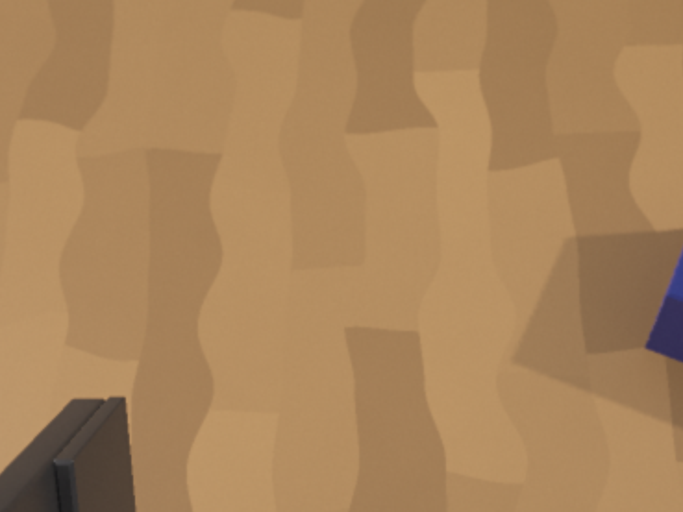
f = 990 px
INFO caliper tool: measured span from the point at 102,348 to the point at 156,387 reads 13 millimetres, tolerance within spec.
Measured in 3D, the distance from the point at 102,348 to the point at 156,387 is 13 millimetres.
